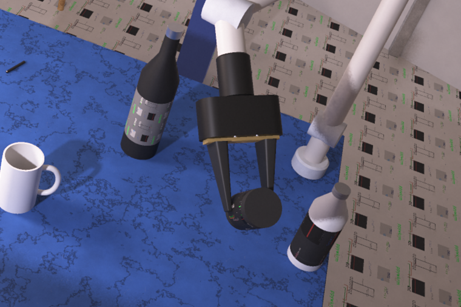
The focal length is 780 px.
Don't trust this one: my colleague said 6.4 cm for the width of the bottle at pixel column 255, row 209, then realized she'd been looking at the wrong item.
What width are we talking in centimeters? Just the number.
5.3
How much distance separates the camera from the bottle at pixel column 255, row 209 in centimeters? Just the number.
107.8
